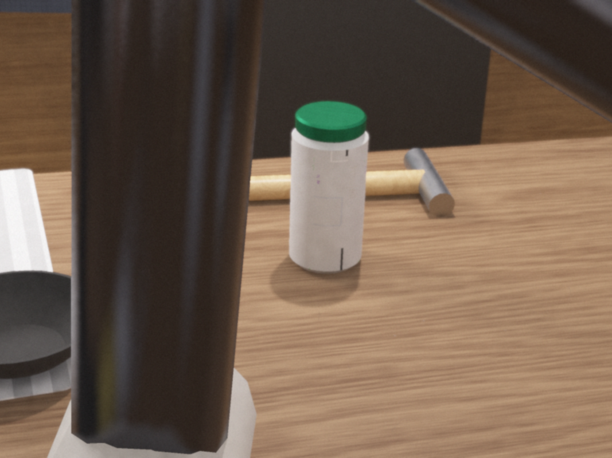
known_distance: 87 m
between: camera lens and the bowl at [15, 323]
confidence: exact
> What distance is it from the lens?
Roughly 86.9 centimetres. The 87 m figure must have the wrong number or unit.
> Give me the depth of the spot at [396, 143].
226.2 centimetres
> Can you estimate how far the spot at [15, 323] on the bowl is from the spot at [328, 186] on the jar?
28.1 centimetres
